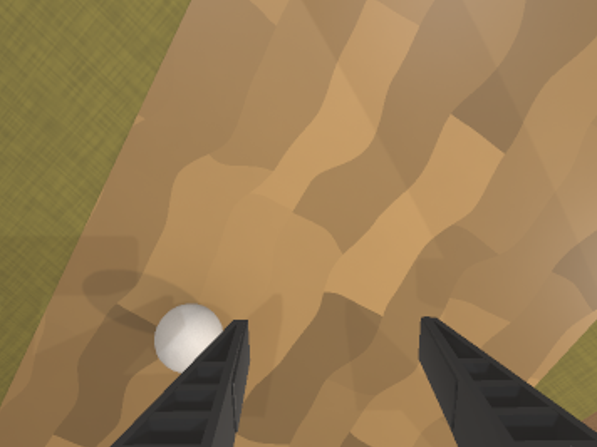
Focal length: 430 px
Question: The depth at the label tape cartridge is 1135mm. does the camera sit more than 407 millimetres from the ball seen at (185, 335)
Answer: no

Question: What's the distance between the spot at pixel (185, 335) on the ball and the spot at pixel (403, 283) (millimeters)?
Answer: around 142 millimetres

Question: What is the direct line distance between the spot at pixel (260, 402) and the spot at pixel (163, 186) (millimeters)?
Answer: around 171 millimetres

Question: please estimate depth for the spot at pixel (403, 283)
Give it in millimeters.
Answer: around 286 millimetres

